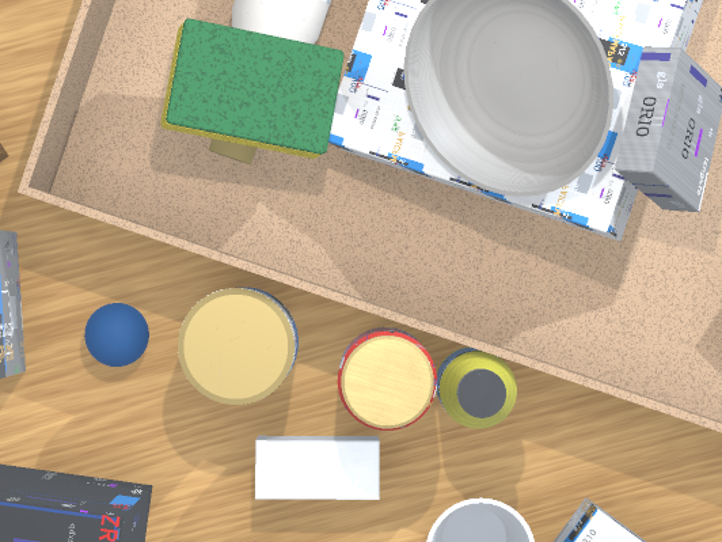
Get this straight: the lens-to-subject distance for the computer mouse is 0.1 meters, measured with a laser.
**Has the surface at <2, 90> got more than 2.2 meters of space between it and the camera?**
nope

